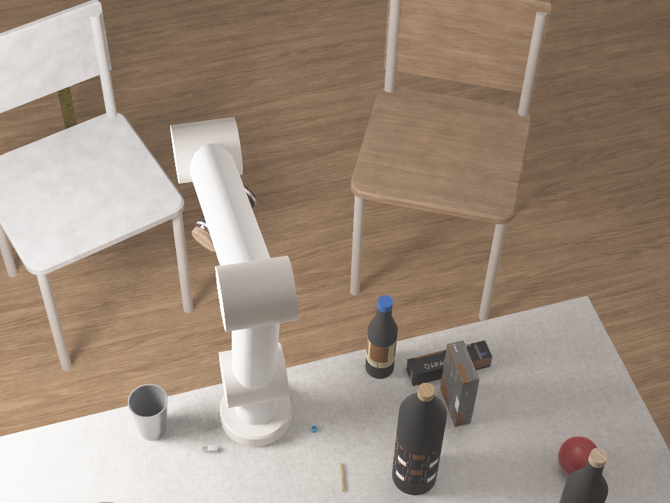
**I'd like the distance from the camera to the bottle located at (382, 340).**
2.49 m

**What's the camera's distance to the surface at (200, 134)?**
2.28 m

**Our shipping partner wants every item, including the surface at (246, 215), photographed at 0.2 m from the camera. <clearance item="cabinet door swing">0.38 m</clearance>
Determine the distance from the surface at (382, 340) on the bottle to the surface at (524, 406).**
0.33 m

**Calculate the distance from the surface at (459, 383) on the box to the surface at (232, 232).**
0.6 m

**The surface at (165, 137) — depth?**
4.02 m

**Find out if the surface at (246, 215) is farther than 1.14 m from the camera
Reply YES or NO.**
YES

